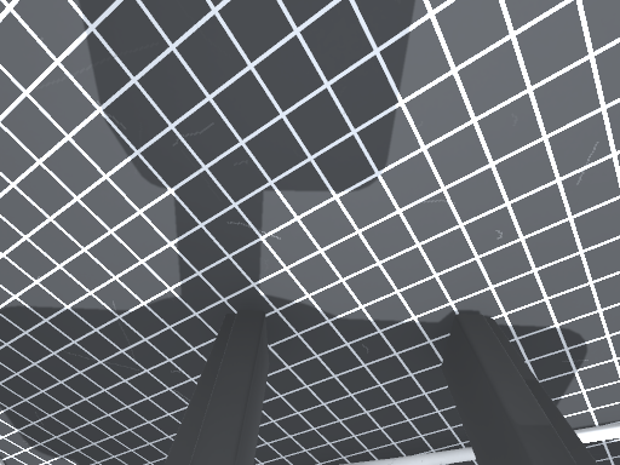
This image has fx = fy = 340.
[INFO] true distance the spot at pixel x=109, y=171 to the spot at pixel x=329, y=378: 7.1 cm.
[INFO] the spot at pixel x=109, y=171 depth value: 6.4 cm.
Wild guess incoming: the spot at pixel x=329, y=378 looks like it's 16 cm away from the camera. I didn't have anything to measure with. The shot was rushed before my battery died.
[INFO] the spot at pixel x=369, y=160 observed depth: 6 cm.
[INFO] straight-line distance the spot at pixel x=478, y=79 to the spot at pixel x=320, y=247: 4 cm.
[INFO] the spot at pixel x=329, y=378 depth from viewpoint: 9 cm.
